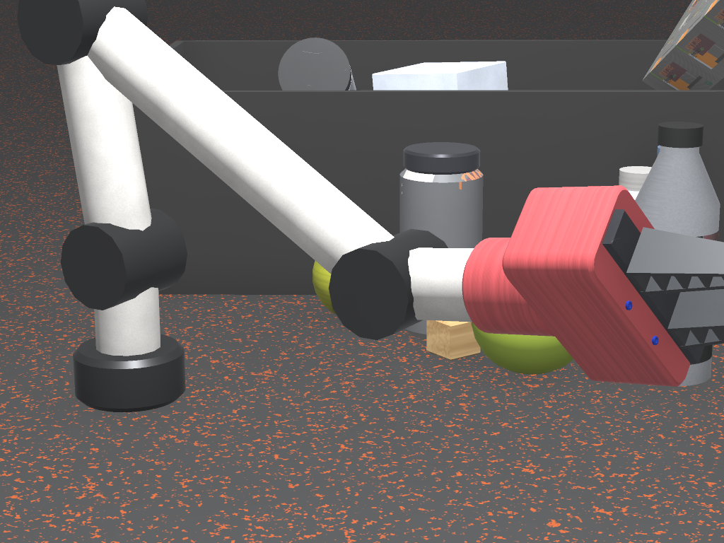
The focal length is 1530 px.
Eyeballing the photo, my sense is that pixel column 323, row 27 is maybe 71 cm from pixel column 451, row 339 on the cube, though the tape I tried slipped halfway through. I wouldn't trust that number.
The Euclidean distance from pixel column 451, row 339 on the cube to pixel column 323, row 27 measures 251 cm.
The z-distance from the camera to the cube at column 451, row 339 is 110 cm.
